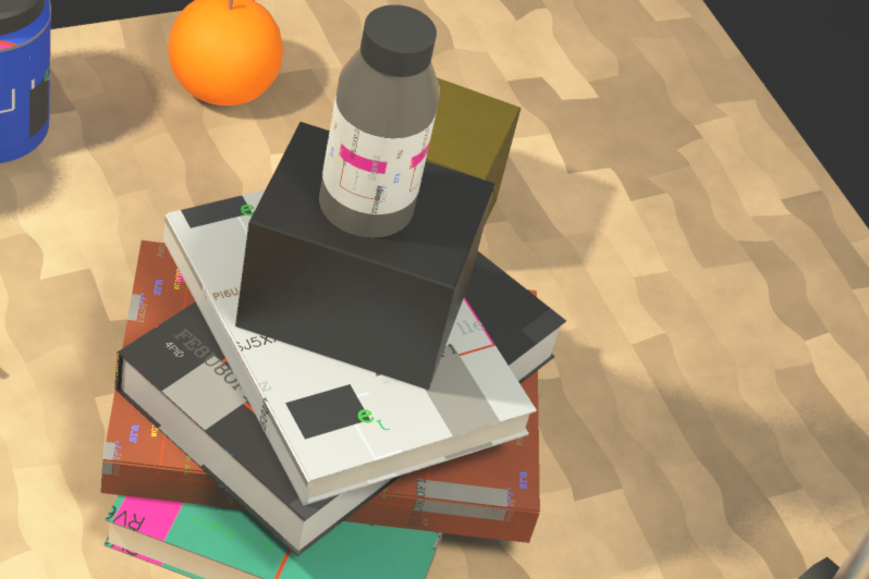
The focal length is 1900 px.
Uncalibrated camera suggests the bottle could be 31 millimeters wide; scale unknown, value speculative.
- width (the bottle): 42 millimeters
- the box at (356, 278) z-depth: 842 millimeters
